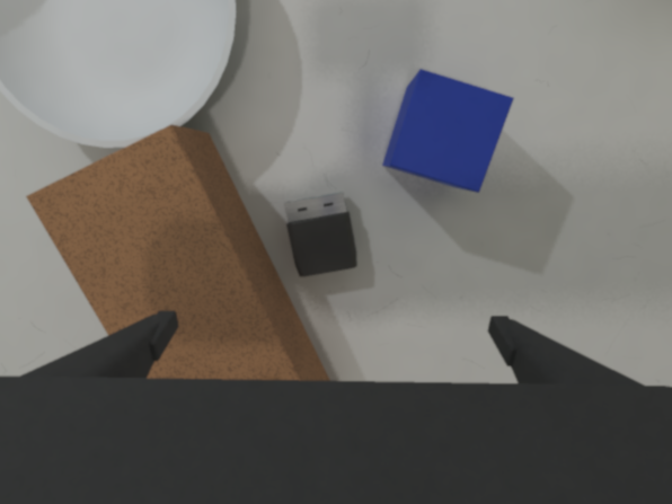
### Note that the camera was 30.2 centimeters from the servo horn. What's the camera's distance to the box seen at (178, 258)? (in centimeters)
16.6

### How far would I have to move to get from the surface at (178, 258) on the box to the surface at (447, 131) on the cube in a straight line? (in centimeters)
12

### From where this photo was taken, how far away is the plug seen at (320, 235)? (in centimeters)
19.7

